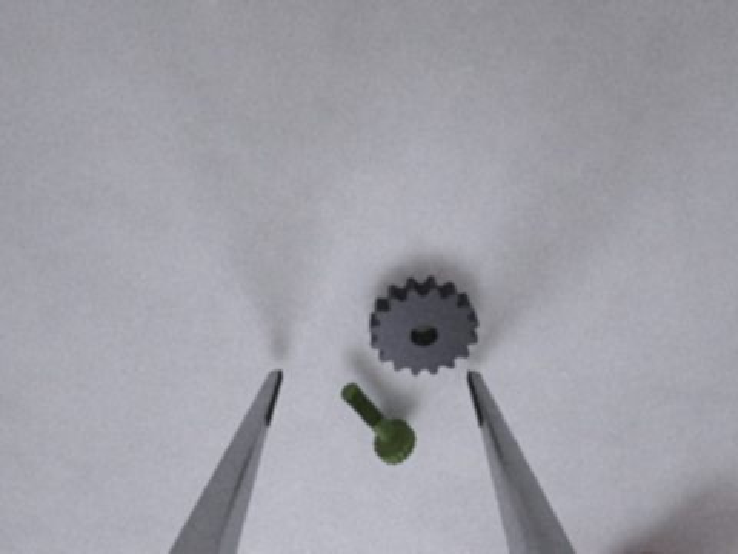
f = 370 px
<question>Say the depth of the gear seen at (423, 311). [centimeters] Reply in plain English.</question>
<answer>Roughly 13cm.</answer>
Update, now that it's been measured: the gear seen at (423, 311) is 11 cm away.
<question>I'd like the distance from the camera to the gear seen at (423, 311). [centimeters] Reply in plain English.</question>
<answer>11cm.</answer>
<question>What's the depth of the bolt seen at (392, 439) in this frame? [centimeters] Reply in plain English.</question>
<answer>13.5cm.</answer>
